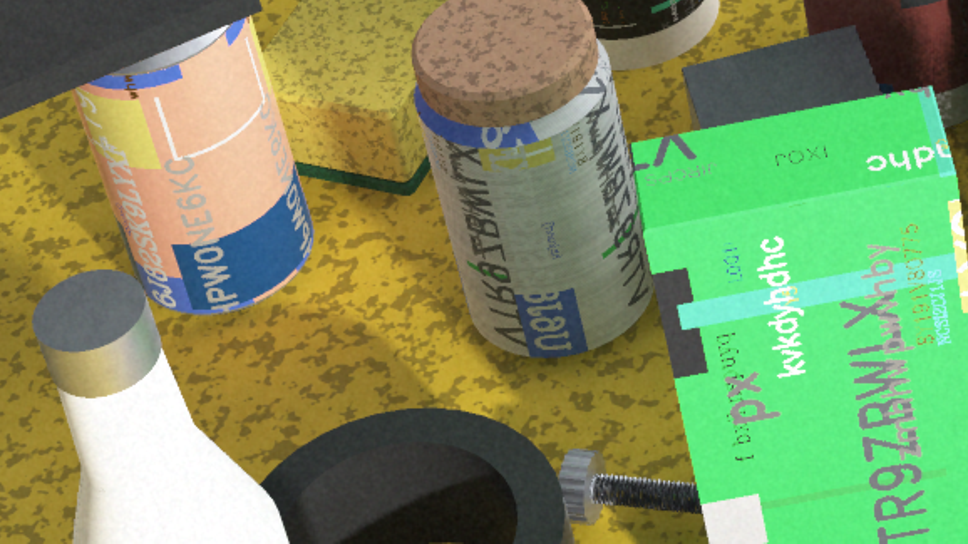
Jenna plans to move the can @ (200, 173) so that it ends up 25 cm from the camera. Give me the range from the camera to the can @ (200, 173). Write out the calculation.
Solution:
Real size ≈ 6.4 cm
Opposite edges: (113, 208), (289, 147)
Size in the image = √((289 − 113)² + (208 − 147)²) = 186 px
Focal length ≈ 3440 px
Depth = focal length × real size / size in the image = 3440 × 6.4 / 186 = 118.4 cm
